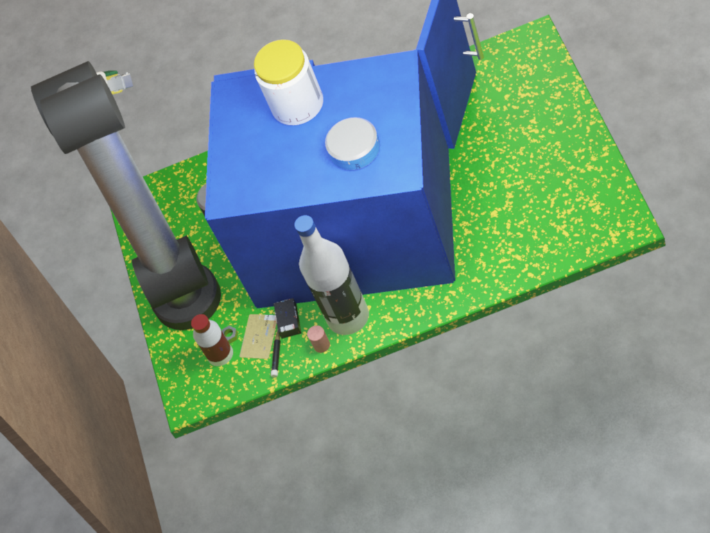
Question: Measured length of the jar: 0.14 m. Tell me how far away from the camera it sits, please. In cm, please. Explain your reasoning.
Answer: Real size ≈ 14.0 cm (from the question)
Edge pixels: (270, 42), (305, 121)
Size in pixels = √((305 − 270)² + (121 − 42)²) = 86 px
Focal length ≈ 1610 px
Distance from the camera = focal length × real size / size in pixels = 1610 × 14.0 / 86 = 262.1 cm
